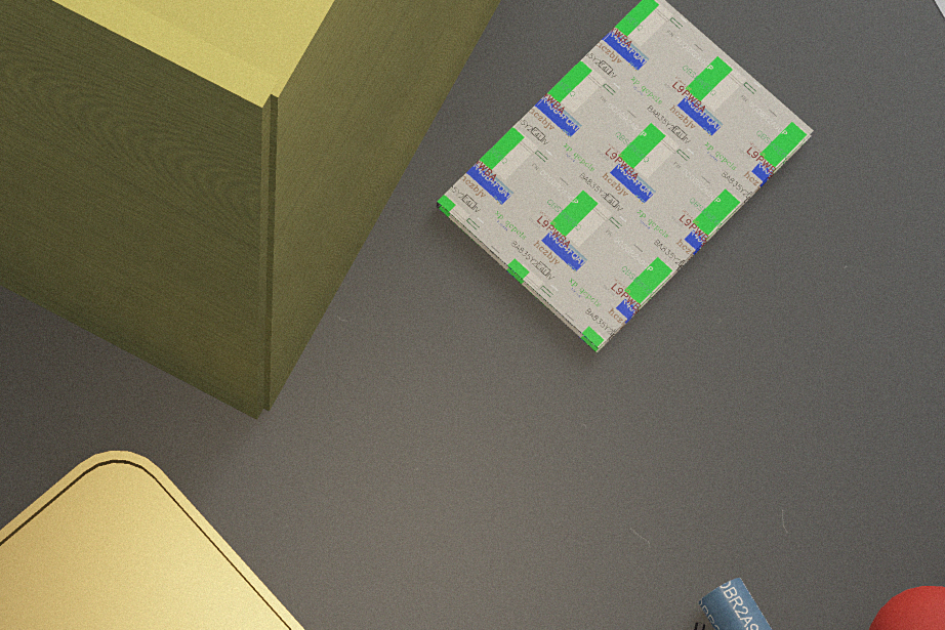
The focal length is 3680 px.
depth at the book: 6.7 feet
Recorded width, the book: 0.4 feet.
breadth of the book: 0.4 feet
